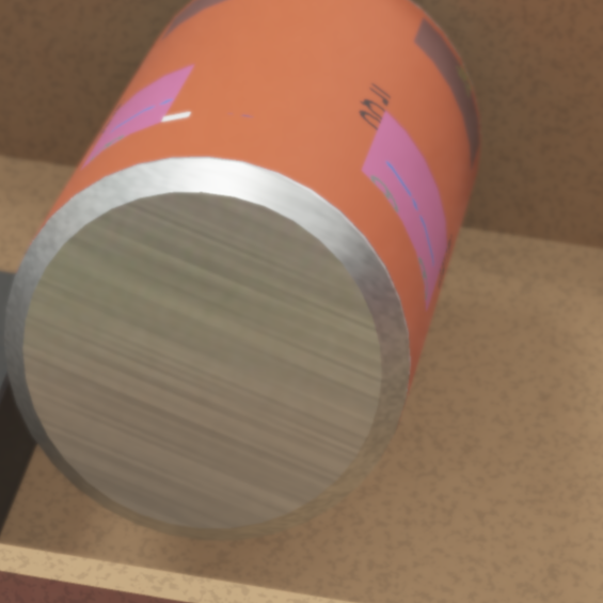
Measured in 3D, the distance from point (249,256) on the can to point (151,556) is 9 centimeters.
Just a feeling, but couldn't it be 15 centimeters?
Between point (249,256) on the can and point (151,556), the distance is 9 centimeters.
